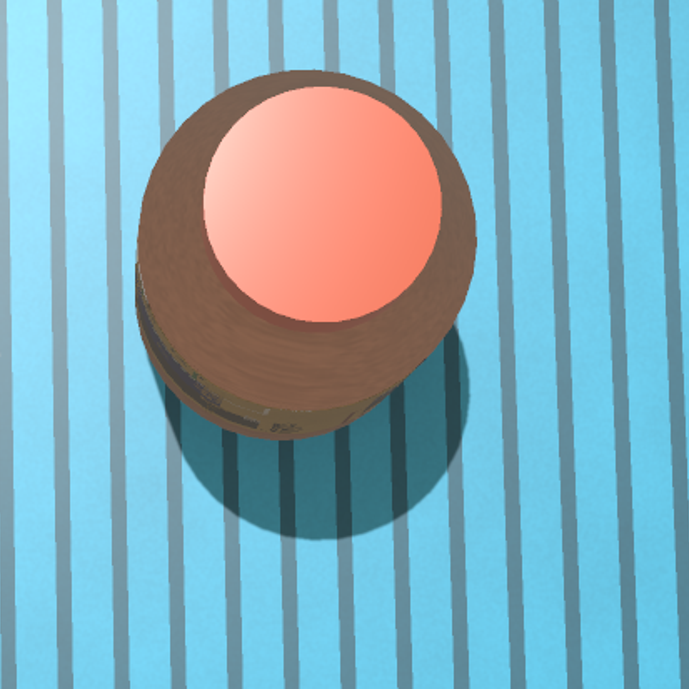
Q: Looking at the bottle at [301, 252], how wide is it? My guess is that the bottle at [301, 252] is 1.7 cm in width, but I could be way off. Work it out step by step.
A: Depth ≈ 42.2 cm
Edges: (176, 132), (413, 369)
Span in the image = sqrt((413 - 176)^2 + (369 - 132)^2) = 335 px
Focal length ≈ 3140 px
True span = depth * span in the image / focal length = 42.2 * 335 / 3140 = 4.5 cm
